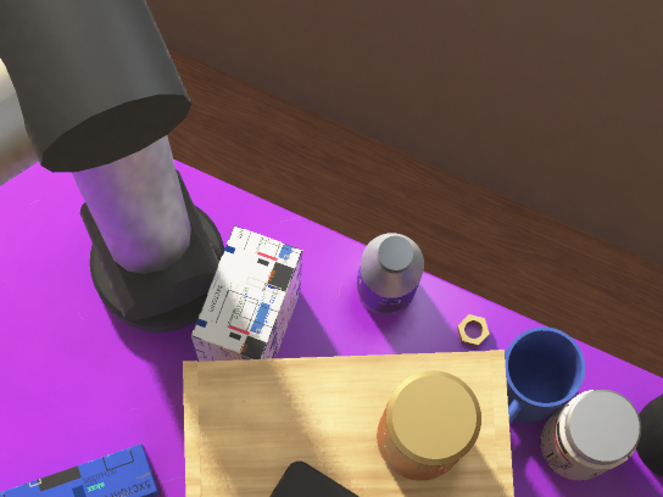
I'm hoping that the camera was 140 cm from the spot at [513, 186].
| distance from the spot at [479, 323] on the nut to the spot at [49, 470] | 41.4 cm |
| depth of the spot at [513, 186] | 227 cm |
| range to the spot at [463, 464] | 122.1 cm |
